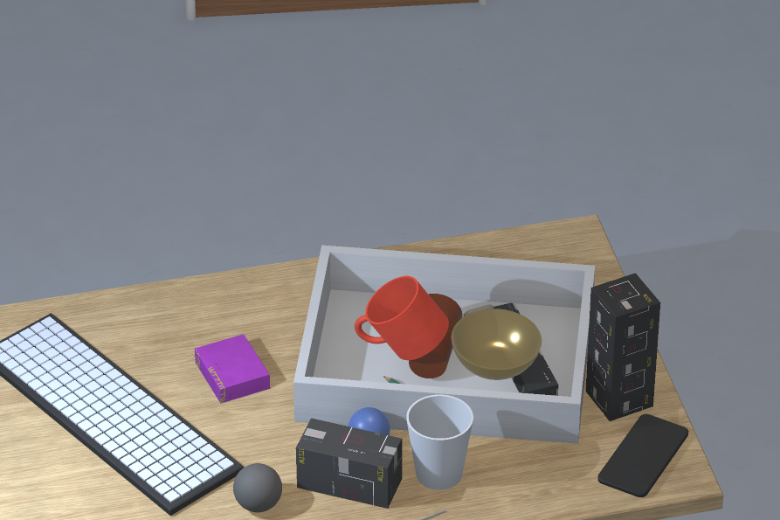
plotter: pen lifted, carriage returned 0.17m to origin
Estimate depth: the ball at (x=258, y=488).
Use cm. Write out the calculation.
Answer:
Actual span ≈ 6.5 cm
Opposite edges: (233, 487), (281, 487)
Span in the image = 281 - 233 = 48 px
Focal length ≈ 3240 px
Distance from the camera = focal length × actual span / span in the image = 3240 × 6.5 / 48 = 438.8 cm
